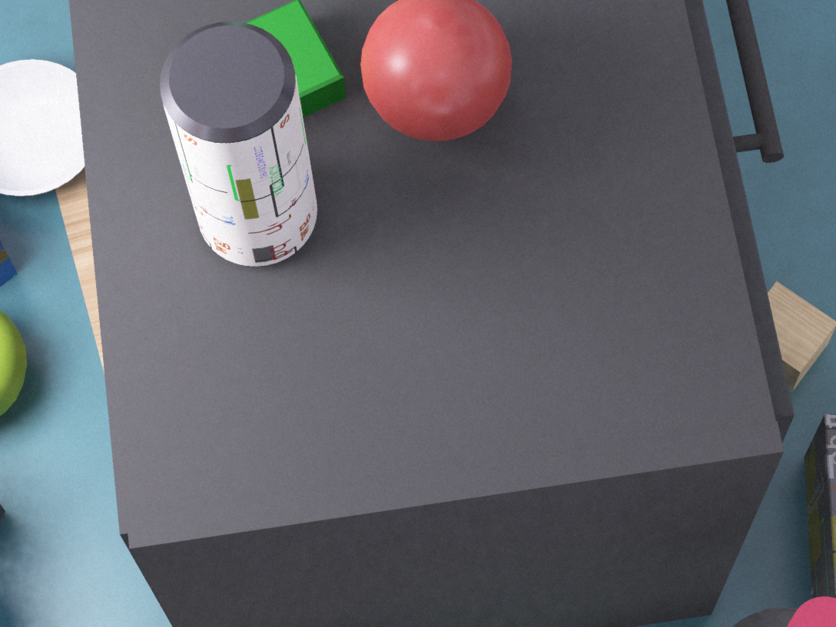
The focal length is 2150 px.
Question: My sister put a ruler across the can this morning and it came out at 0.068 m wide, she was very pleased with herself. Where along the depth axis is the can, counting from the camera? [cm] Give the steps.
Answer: True size = 6.8 cm (as stated)
Opposite edges: (180, 159), (304, 128)
Apparent size = √((304 - 180)² + (159 - 128)²) = 128 px
Depth = focal length × true size / apparent size = 2150 × 6.8 / 128 = 114.2 cm
